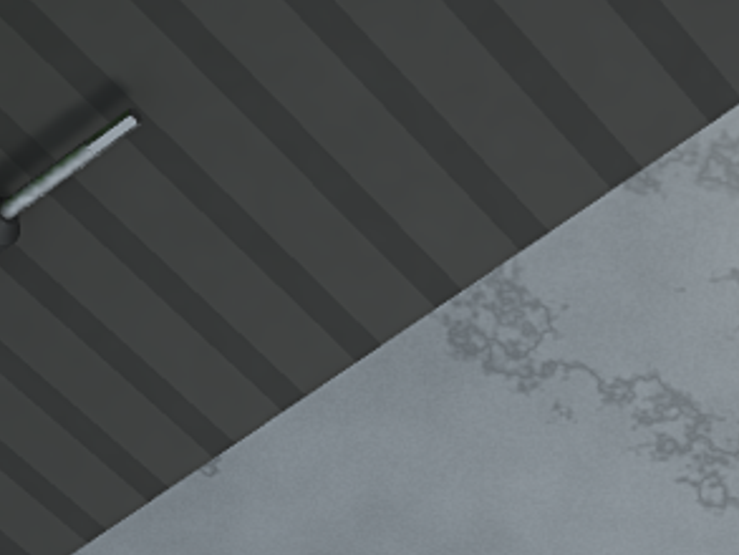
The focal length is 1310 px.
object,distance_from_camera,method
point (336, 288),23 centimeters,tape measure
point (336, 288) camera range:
23 centimeters.
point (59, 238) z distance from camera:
23.3 centimeters.
